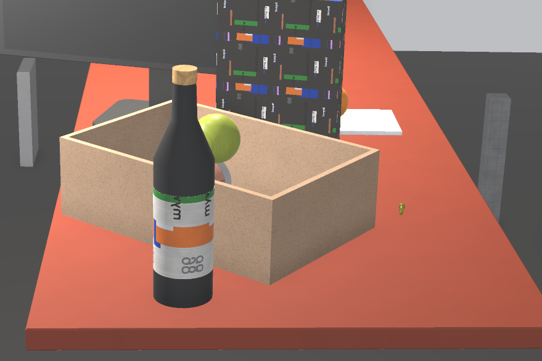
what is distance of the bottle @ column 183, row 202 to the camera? 1.56 metres.
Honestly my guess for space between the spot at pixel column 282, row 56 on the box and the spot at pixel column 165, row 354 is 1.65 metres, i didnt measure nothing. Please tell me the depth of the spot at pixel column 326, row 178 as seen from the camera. 1.73 metres.
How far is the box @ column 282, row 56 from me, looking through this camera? 1.96 metres.
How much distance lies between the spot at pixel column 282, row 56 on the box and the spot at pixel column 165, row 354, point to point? 1.67 metres.
